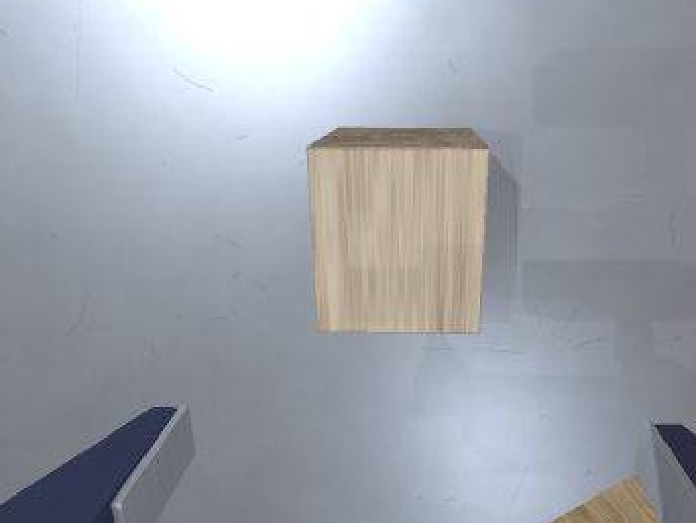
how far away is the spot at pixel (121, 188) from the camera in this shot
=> 234 millimetres
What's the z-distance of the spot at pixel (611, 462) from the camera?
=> 251 millimetres
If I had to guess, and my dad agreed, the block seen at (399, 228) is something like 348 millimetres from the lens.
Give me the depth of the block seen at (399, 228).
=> 157 millimetres
